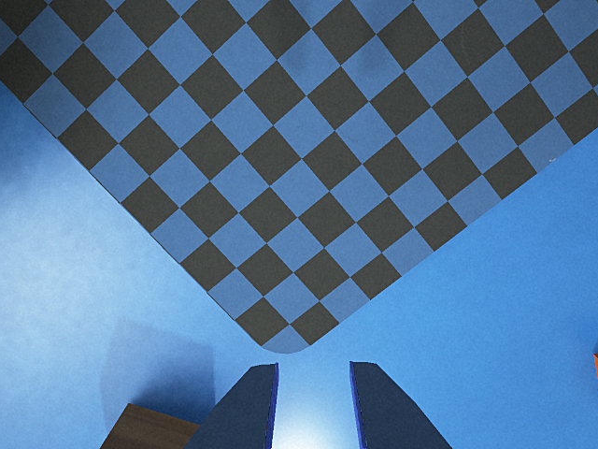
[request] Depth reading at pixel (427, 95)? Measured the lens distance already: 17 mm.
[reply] It looks closer to 17 cm, so I'd double-check that 17 mm.
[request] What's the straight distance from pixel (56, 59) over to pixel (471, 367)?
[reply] 20.5 cm.
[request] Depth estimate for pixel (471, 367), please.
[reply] 20.1 cm.
